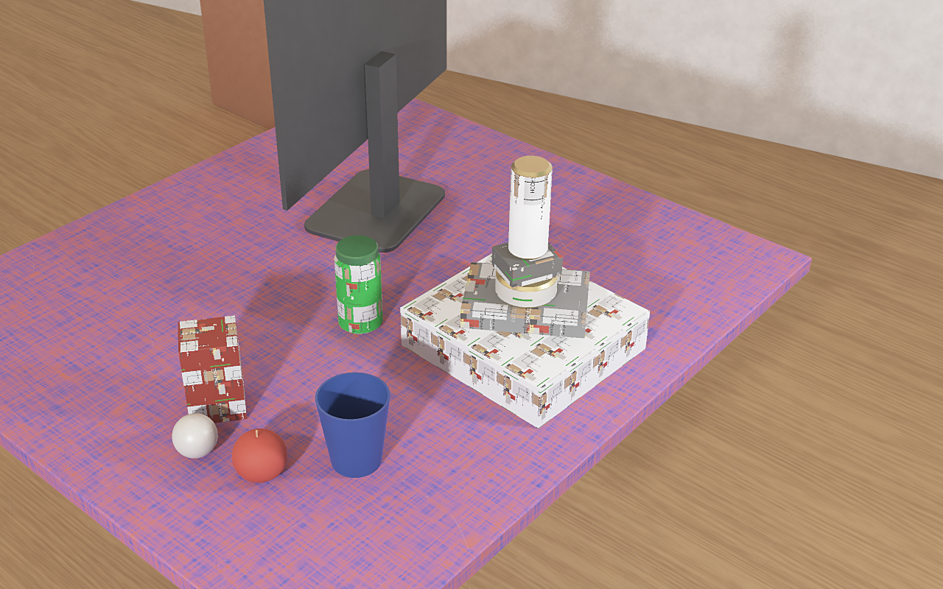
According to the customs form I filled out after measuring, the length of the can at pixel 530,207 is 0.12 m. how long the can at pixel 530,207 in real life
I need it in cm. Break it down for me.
True size ≈ 12.0 cm (your figure)
There's nothing to calculate: the length is 12.0 cm.
